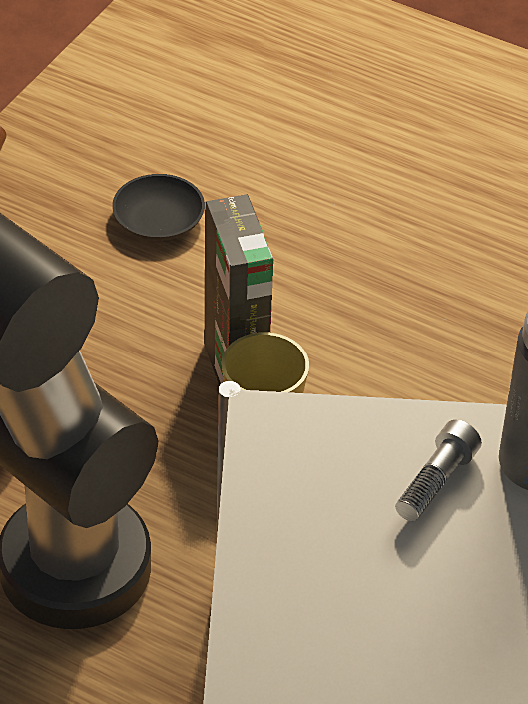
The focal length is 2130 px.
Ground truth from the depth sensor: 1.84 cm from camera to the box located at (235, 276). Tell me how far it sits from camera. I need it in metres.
1.84 cm can't be right. It looks like about 1.84 m.
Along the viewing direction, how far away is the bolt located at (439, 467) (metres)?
1.56 m
